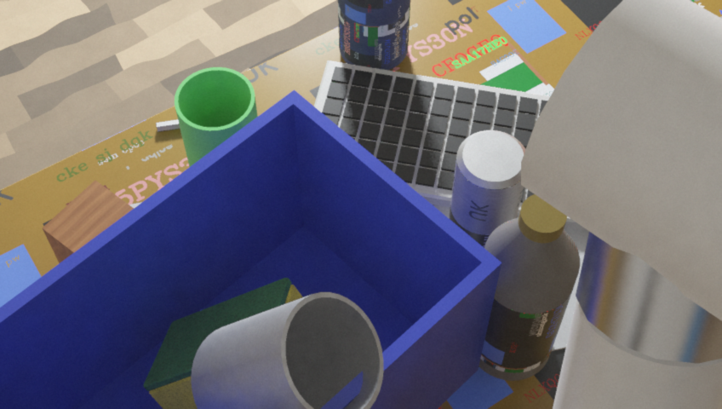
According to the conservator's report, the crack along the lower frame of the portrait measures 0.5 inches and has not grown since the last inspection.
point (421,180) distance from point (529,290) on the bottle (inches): 9
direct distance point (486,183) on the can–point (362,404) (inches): 8
